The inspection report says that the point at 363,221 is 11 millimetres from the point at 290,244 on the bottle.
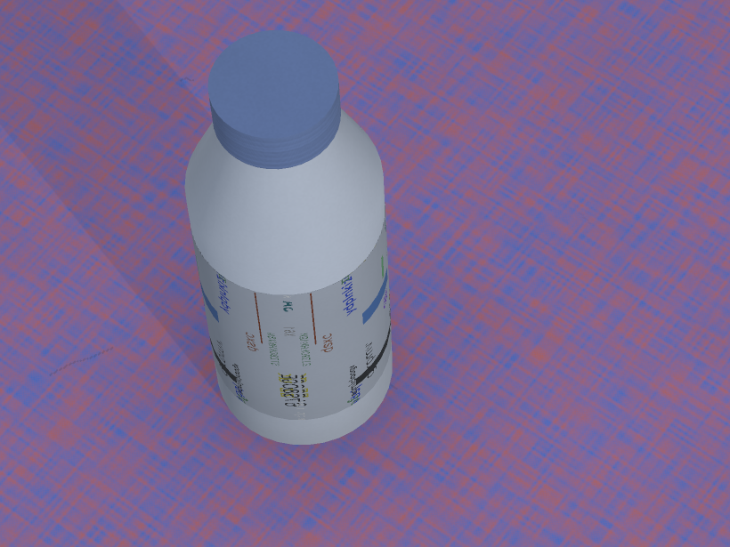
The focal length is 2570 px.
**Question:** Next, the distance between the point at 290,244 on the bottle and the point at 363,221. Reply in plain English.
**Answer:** Measured point to point, the point at 290,244 on the bottle and the point at 363,221 are 11 millimetres apart.

